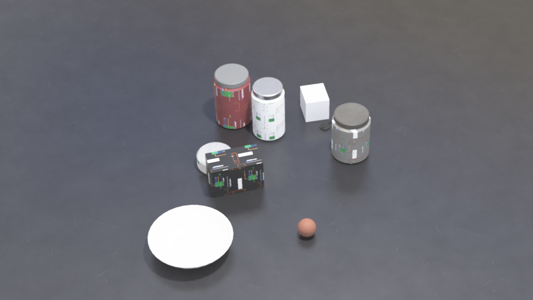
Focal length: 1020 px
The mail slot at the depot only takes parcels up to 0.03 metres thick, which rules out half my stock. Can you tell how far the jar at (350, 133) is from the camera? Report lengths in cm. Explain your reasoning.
Actual size: about 13.9 cm
Edge pixels: (350, 163), (351, 103)
Size in the image = sqrt((351 - 350)^2 + (163 - 103)^2) = 60 px
Distance from the camera = focal length * actual size / size in the image = 1020 * 13.9 / 60 = 236.3 cm
